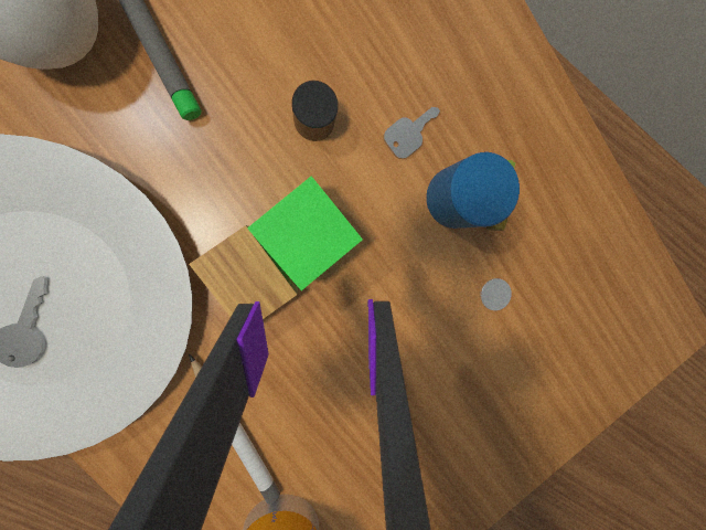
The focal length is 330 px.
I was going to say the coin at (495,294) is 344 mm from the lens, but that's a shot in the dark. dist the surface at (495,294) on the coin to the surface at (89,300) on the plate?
277 mm
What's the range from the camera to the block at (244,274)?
199 mm
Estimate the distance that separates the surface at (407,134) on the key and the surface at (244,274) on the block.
144 mm
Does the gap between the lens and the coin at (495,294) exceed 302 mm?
no
